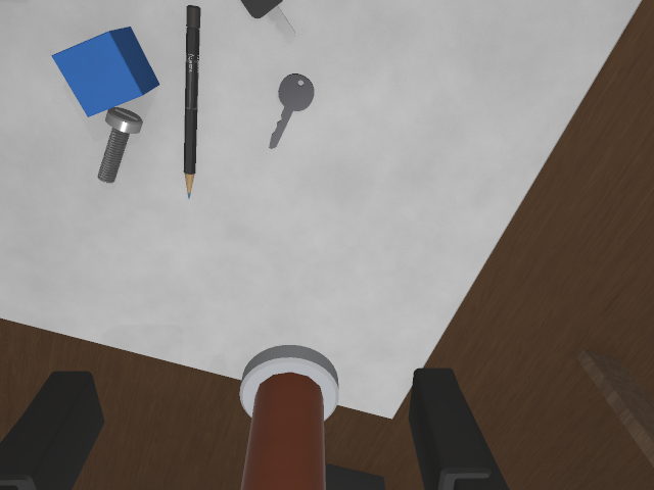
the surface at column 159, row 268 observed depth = 15.8 in.
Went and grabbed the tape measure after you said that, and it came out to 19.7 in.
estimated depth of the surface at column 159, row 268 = 19.7 in.
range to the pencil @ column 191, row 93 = 16.2 in.
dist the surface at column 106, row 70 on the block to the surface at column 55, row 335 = 60.5 in.
